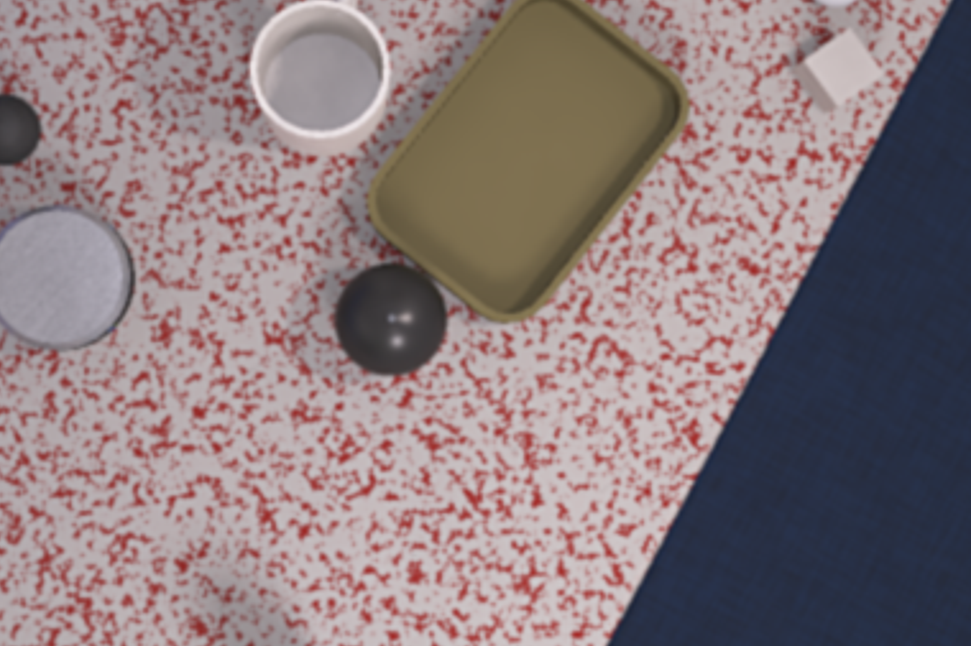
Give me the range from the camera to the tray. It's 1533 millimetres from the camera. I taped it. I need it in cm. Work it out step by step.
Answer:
Depth = 153.3 cm (your figure)
There's nothing to calculate: the depth is 153.3 cm.
